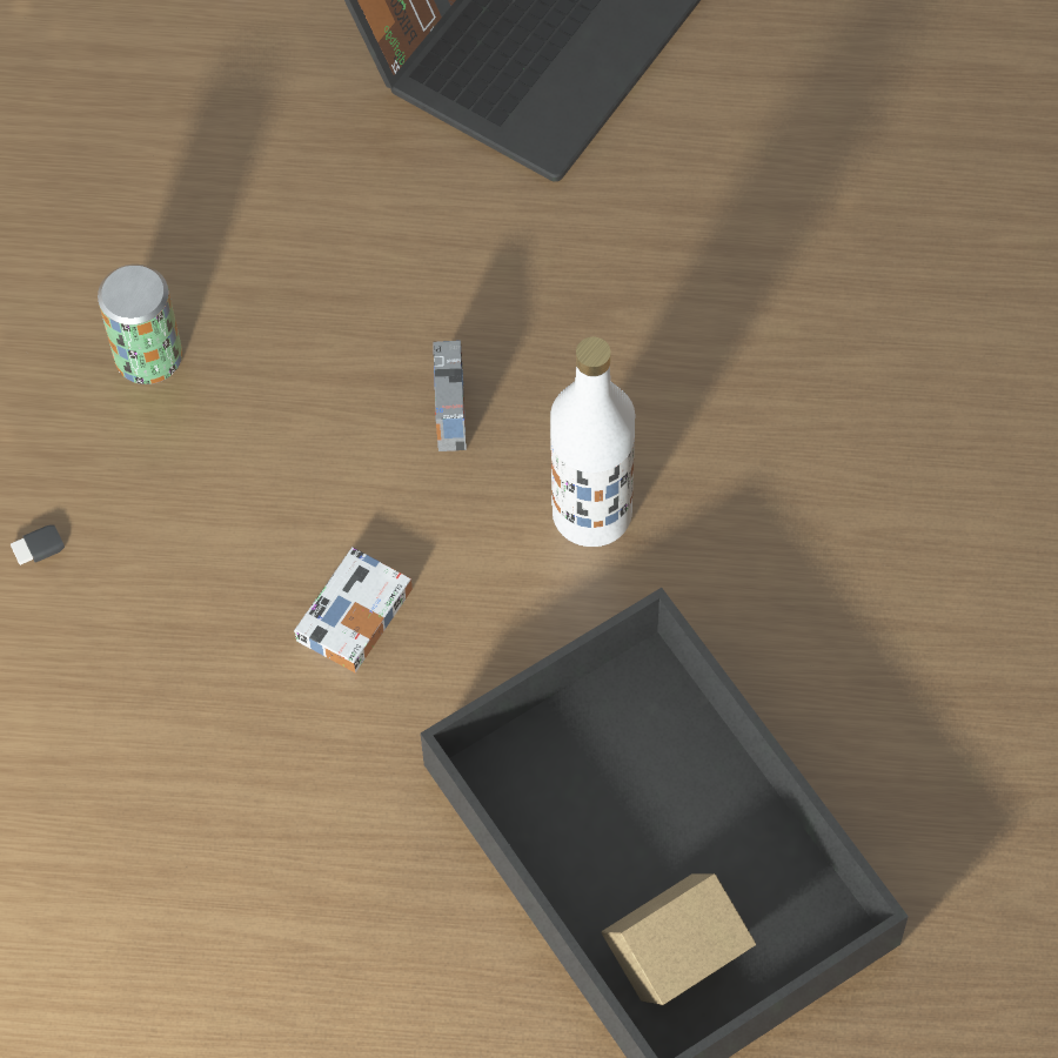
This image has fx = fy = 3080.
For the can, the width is 0.06 meters.
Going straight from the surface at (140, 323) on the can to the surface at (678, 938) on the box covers 0.77 meters.
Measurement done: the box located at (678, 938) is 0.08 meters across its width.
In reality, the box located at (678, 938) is 0.08 meters wide.
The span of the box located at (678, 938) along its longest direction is 0.11 meters.
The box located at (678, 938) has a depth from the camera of 2.67 meters.
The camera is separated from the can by 2.9 meters.
